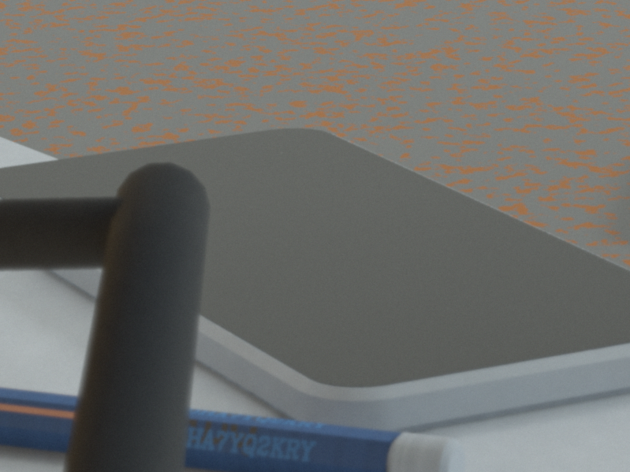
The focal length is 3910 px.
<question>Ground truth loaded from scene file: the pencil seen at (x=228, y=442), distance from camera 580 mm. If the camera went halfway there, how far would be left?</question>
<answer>290 mm</answer>
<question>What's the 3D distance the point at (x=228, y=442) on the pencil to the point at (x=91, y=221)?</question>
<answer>152 mm</answer>
